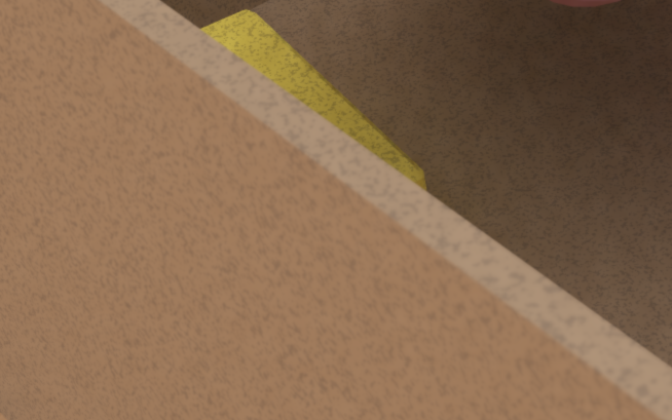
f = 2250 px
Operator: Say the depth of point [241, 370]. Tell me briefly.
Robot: The depth of point [241, 370] is 0.368 m.
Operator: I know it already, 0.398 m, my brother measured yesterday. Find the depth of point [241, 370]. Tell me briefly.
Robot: Relative to the camera, point [241, 370] sits at a depth of 0.398 m.
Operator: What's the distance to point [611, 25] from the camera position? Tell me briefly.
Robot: Seen from the camera, point [611, 25] lies at a depth of 0.655 m.
